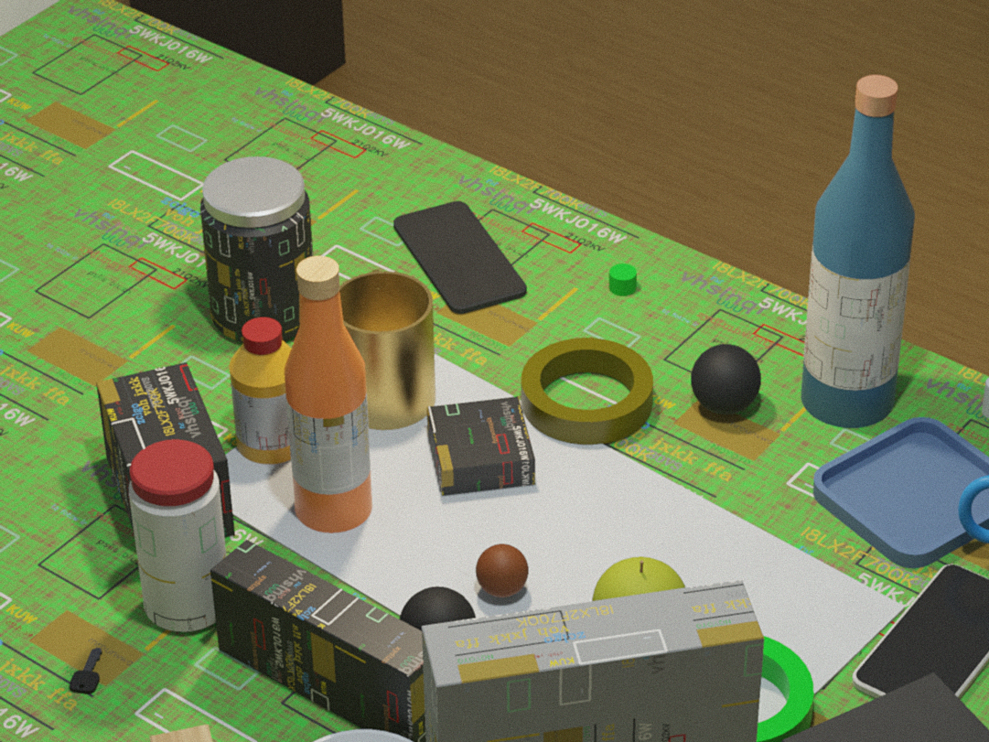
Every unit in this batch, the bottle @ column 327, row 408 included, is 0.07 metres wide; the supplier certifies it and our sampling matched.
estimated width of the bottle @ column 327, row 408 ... 0.07 metres
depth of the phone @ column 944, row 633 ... 2.35 metres
